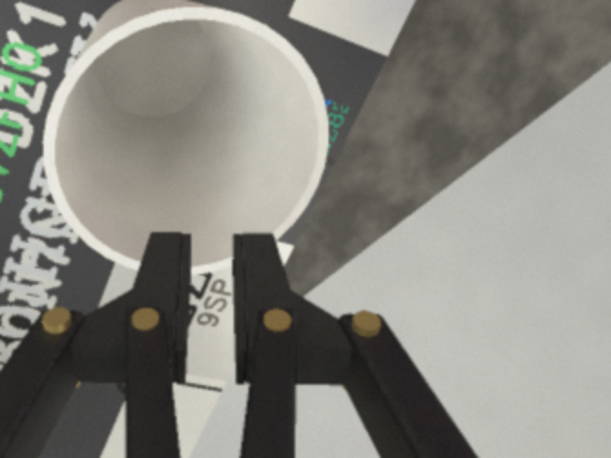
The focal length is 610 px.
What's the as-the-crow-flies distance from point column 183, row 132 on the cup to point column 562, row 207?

Somewhere around 154.1 centimetres.

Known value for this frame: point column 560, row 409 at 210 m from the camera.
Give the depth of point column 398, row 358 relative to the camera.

I'd say 10.3 centimetres.

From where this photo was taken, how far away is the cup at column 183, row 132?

25.9 centimetres.

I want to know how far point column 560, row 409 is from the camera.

About 205.4 centimetres, going by the photo. Is 210 m a typo?

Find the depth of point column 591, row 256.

It's about 176.2 centimetres away.

